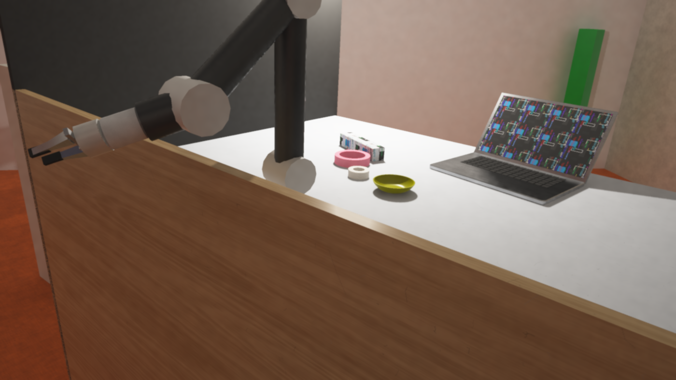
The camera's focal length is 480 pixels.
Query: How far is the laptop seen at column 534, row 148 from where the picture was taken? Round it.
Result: roughly 139 centimeters
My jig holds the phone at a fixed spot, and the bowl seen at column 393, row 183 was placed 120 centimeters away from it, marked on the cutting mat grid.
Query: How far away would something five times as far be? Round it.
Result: 600 centimeters
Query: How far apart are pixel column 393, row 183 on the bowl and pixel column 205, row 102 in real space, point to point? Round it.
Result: roughly 66 centimeters
